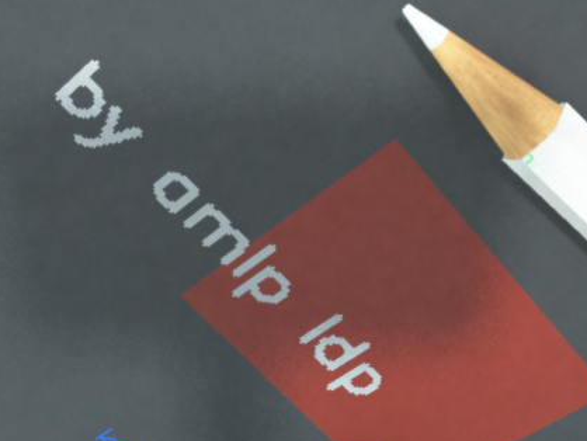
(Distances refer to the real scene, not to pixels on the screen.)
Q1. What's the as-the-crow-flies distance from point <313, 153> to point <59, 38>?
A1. ~1.5 inches

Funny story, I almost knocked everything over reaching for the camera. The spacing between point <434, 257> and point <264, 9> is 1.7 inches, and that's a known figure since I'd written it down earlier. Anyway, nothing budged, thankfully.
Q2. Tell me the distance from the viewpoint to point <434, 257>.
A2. ~4.3 inches

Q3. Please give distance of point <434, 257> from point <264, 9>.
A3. 1.7 inches

